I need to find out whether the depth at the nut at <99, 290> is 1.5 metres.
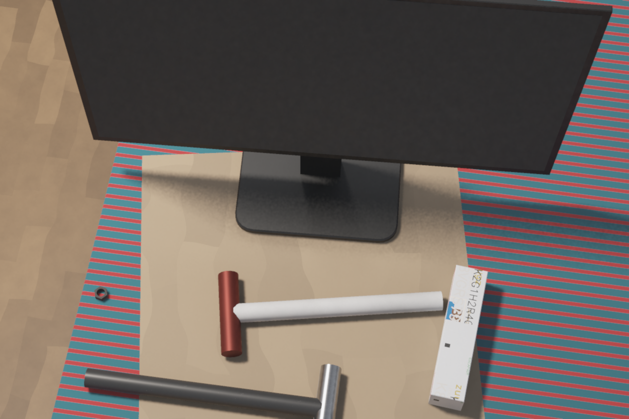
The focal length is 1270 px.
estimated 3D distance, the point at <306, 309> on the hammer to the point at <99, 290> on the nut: 0.27 metres
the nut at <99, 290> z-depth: 1.67 metres
